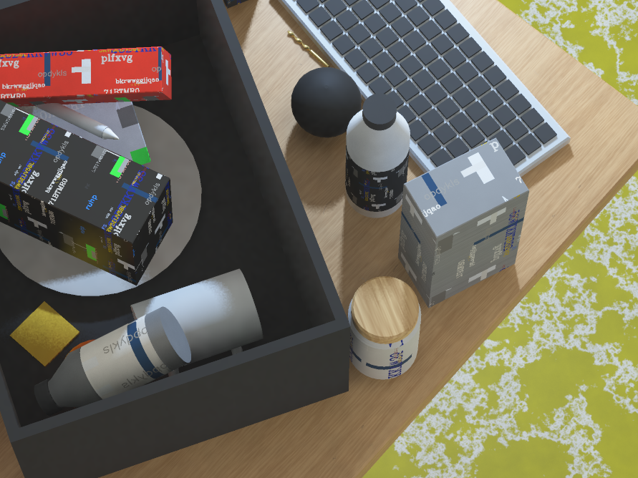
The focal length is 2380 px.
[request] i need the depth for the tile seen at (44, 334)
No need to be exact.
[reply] 2.2 metres
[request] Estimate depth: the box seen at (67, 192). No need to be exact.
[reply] 2 metres
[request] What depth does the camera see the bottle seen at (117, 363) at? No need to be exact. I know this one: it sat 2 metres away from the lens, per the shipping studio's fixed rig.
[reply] 2 metres
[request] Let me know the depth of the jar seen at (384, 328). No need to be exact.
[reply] 2 metres
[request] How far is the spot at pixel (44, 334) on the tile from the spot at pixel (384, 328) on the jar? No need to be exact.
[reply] 0.3 metres
